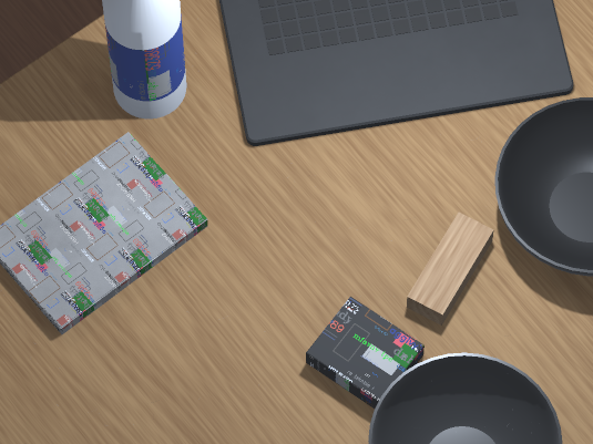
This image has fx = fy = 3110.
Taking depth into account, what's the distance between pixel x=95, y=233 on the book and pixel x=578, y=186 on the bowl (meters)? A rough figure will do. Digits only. 0.5
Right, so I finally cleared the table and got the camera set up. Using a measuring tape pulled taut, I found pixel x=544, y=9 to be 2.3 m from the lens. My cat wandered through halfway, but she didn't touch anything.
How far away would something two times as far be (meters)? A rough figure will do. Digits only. 4.6
